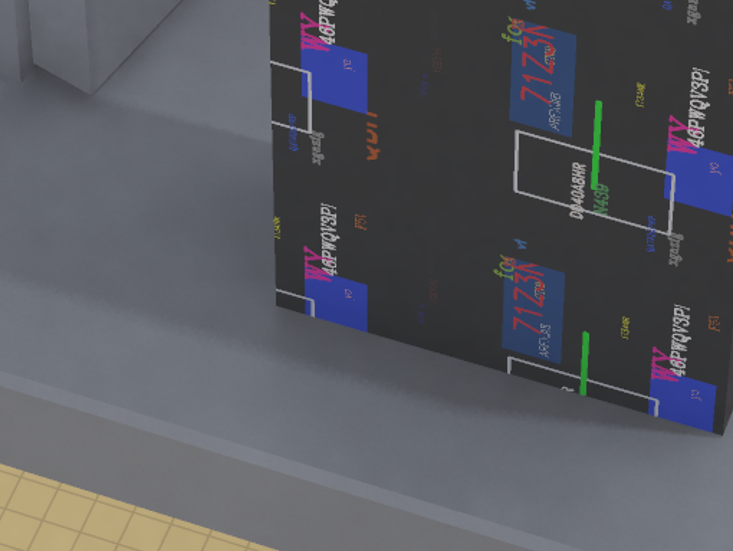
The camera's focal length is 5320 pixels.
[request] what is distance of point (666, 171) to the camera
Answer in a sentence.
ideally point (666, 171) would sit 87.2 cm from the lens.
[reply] Point (666, 171) is at a depth of 92.2 cm.
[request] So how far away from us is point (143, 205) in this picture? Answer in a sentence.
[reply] Relative to the camera, point (143, 205) sits at a depth of 101 cm.
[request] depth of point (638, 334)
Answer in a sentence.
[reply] Point (638, 334) has a depth from the camera of 96.2 cm.
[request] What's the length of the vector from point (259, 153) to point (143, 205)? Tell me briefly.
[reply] Straight-line distance, point (259, 153) to point (143, 205): 2.5 cm.
